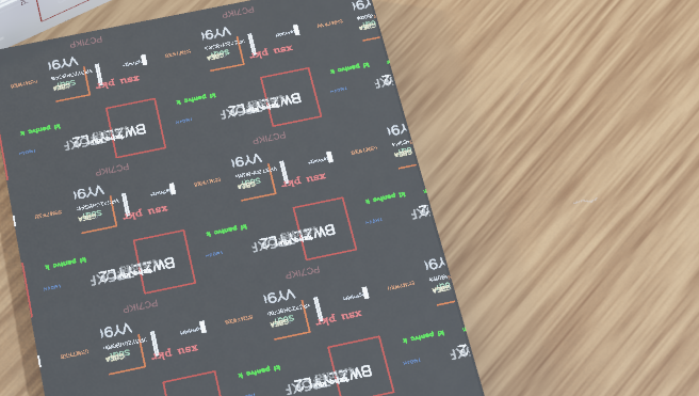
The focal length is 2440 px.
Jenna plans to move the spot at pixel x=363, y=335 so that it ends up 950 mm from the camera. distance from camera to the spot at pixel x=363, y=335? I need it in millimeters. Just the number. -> 794
